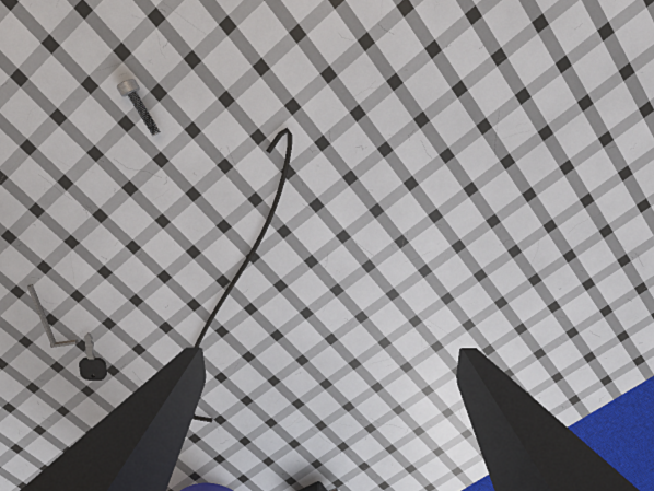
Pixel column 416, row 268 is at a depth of 39.3 cm.
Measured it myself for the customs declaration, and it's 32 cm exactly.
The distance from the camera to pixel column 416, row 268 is 32 cm.
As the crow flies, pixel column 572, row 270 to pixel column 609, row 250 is 3 cm.
